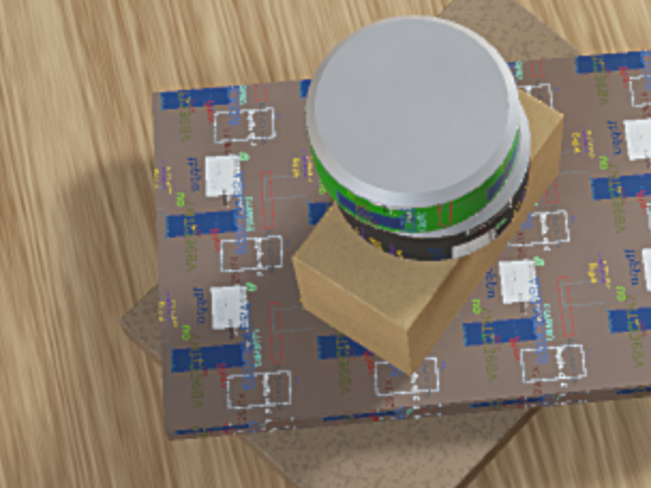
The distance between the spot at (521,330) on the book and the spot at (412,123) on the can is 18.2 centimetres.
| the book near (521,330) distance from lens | 106.8 centimetres |
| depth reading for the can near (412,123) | 93.9 centimetres |
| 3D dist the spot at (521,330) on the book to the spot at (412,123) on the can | 18.2 centimetres |
